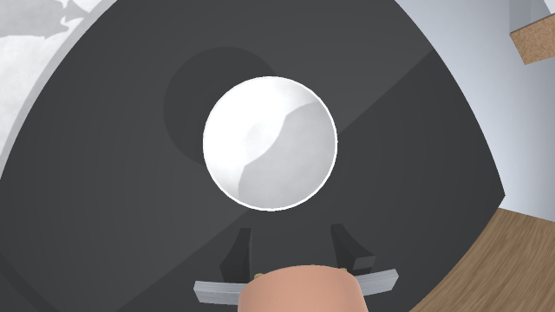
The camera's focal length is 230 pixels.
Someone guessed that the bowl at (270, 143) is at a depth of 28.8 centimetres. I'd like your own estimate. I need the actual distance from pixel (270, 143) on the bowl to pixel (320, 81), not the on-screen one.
11.7 centimetres
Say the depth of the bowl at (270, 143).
31.7 centimetres
